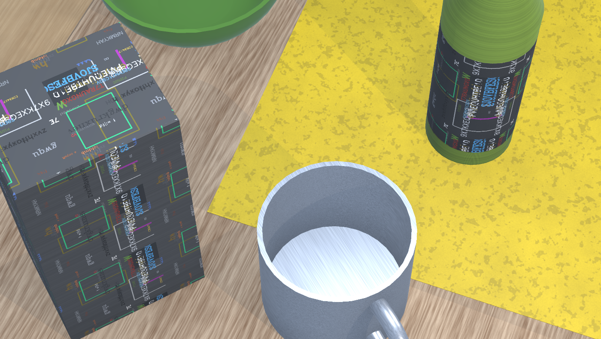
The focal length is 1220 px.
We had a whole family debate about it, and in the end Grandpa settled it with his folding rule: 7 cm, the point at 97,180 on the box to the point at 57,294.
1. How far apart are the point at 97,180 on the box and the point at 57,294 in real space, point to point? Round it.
7 cm
